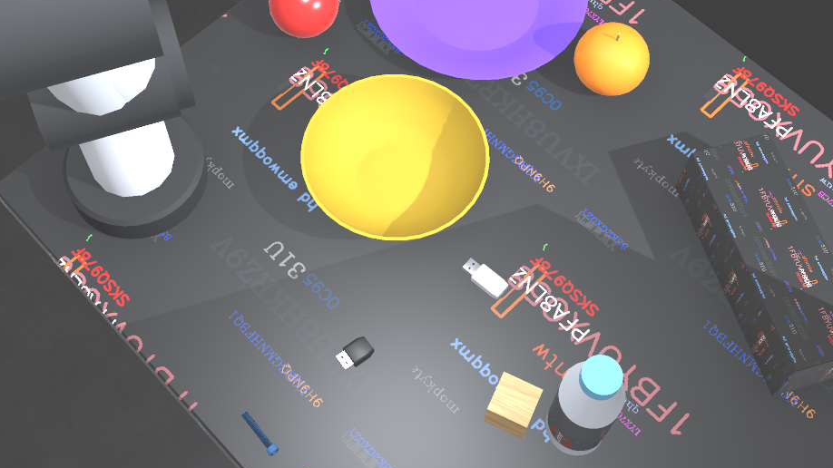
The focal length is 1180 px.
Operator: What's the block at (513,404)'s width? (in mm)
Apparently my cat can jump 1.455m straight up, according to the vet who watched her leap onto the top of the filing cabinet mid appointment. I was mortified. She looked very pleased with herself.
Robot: My estimate is 34 millimeters.
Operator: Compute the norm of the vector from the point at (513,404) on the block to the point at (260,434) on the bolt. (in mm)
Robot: Approximately 206 millimeters.
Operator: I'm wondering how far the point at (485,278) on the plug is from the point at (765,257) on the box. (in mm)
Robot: The distance is about 232 millimeters.
